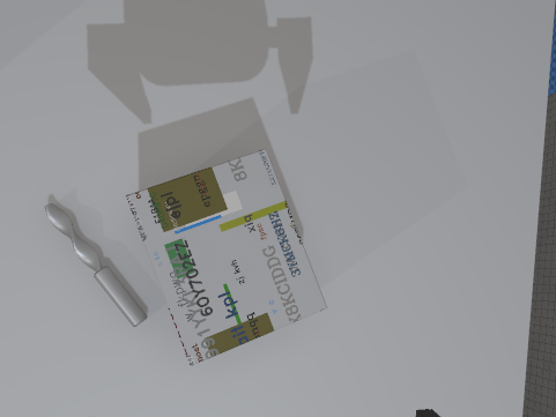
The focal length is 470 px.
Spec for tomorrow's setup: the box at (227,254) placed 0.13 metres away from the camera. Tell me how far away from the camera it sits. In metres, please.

0.295 metres.

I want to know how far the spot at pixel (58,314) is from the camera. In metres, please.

0.344 metres.

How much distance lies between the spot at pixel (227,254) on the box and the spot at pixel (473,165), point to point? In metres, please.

0.256 metres.

